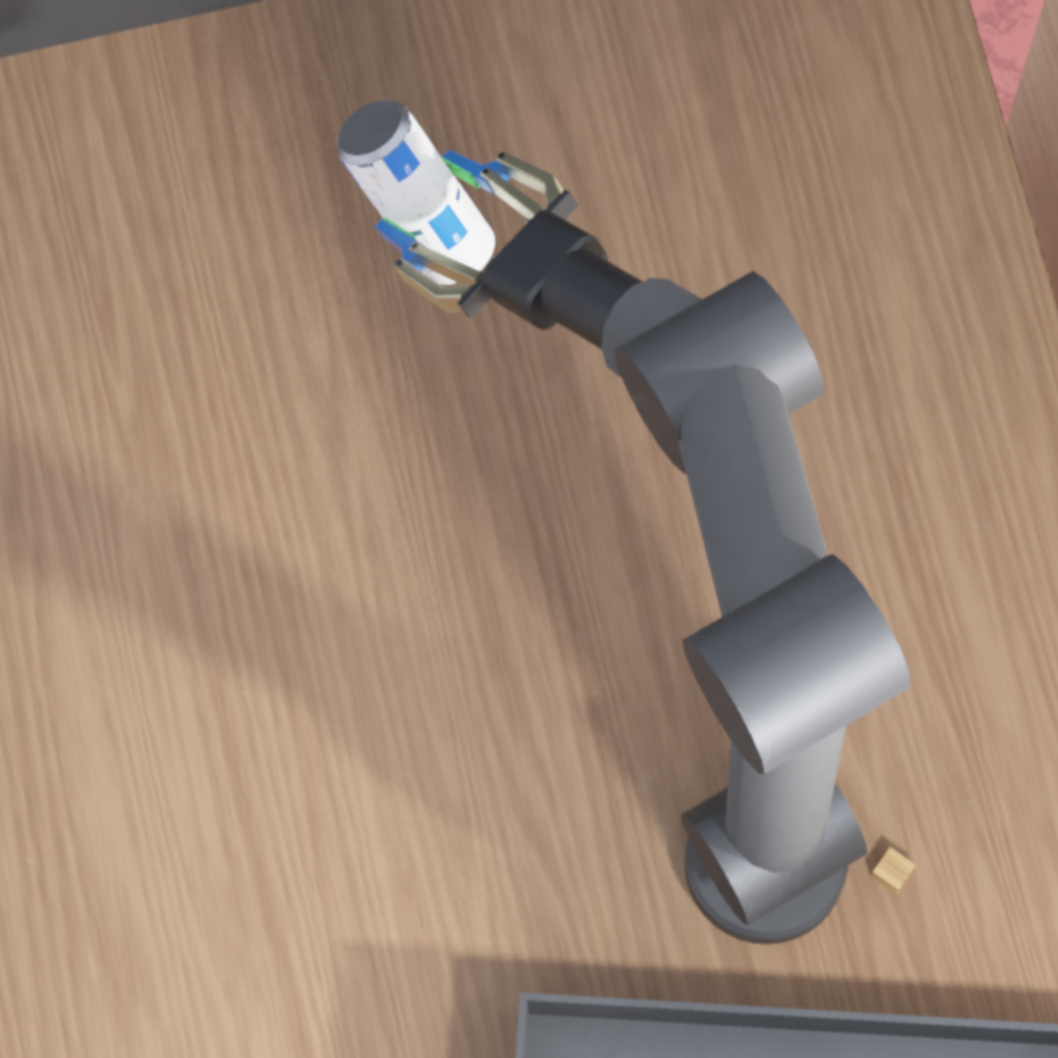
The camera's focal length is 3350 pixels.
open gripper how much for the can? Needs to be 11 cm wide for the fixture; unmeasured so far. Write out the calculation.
Depth ~ 215.6 cm
Endpoints: (382, 215), (448, 168)
Apparent size = sqrt((448 - 382)**2 + (215 - 168)**2) = 81 px
Actual size = depth * apparent size / focal length = 215.6 * 81 / 3350 = 5.2 cm
